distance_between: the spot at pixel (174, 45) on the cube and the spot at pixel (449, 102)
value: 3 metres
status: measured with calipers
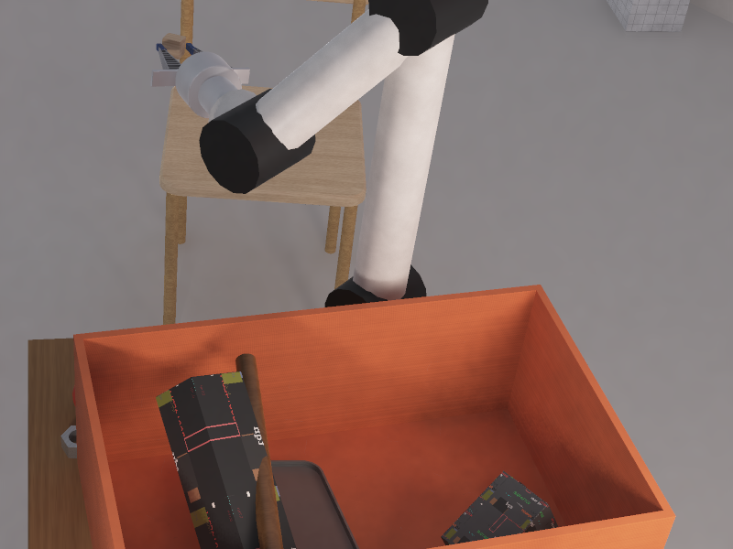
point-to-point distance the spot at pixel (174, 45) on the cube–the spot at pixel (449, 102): 3 metres
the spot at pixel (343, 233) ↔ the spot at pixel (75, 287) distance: 0.92 metres
